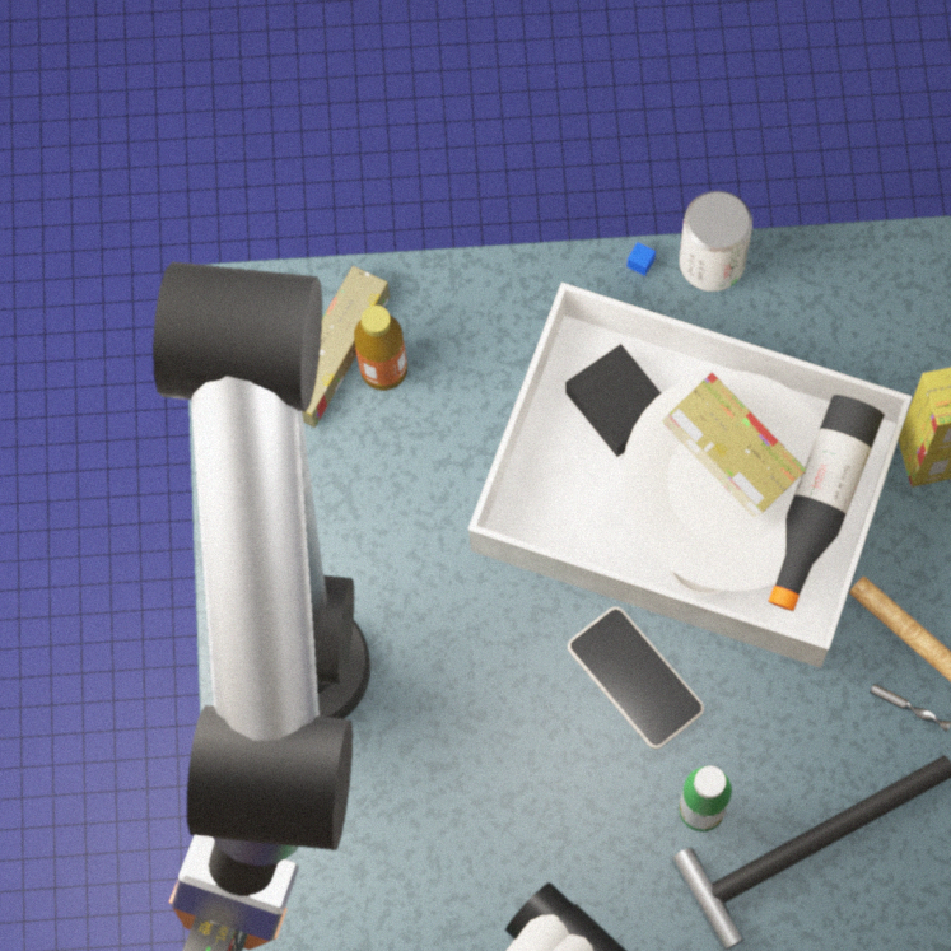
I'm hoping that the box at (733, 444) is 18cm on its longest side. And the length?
14cm
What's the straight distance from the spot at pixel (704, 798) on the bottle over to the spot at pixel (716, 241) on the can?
62cm
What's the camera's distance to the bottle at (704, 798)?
246cm
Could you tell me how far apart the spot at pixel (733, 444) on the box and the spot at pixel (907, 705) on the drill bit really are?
34cm
